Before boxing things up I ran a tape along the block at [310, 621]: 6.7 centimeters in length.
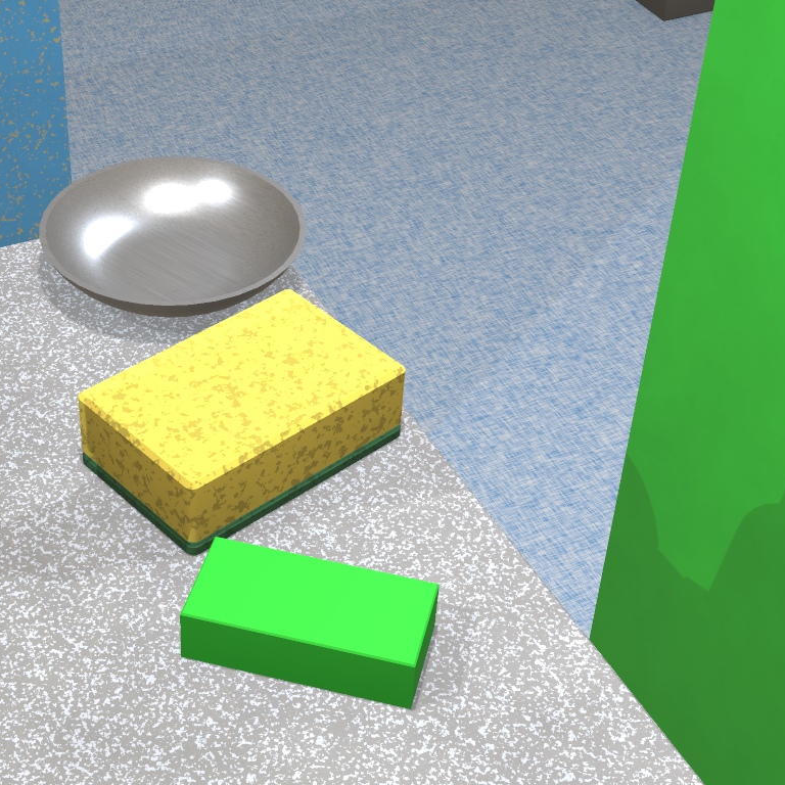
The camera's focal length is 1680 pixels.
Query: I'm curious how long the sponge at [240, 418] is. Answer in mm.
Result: 93 millimetres
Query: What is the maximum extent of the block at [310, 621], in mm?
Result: 67 millimetres
